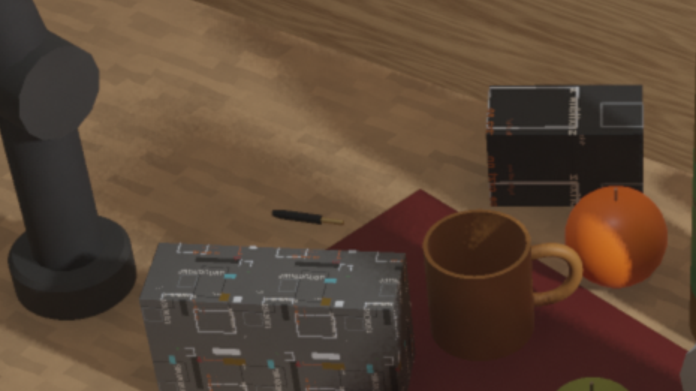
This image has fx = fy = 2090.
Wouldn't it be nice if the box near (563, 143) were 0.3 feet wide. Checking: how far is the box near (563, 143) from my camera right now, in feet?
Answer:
5.2
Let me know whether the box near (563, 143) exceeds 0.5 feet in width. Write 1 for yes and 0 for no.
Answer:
0
